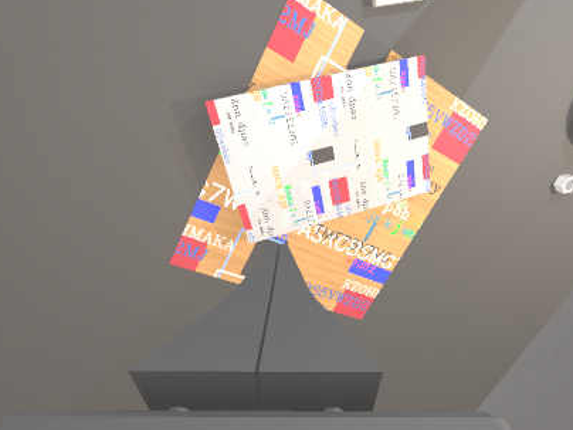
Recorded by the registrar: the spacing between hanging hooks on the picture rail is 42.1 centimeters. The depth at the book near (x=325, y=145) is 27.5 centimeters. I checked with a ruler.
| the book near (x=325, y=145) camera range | 27.5 centimeters |
